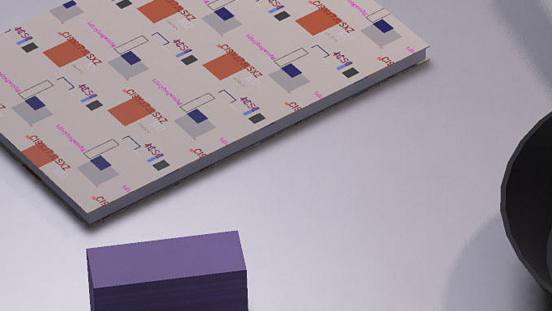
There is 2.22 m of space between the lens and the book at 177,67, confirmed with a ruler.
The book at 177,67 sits 2.22 m from the camera.
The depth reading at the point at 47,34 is 2.25 m.
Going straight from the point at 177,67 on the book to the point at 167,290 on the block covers 0.21 m.
